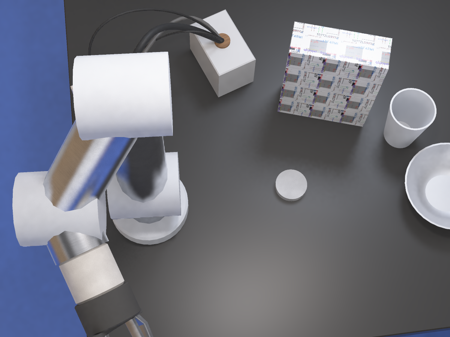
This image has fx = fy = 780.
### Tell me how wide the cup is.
0.08 m.

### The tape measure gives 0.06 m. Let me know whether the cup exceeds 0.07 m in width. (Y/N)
N.

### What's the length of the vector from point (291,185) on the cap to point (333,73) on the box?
0.17 m.

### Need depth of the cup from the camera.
1.08 m.

